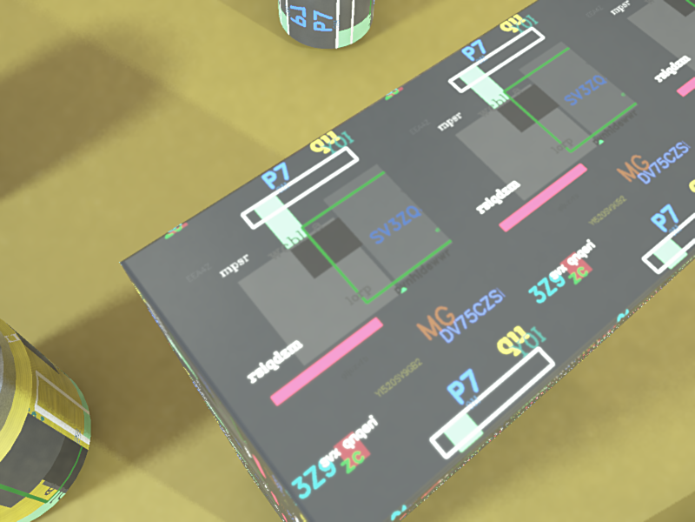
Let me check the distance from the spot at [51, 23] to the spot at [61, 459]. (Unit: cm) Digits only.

29.5

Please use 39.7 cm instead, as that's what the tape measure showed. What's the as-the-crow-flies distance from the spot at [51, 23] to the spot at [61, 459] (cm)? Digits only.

39.7

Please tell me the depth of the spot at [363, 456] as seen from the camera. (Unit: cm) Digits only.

13.9

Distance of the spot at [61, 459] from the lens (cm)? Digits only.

39.1

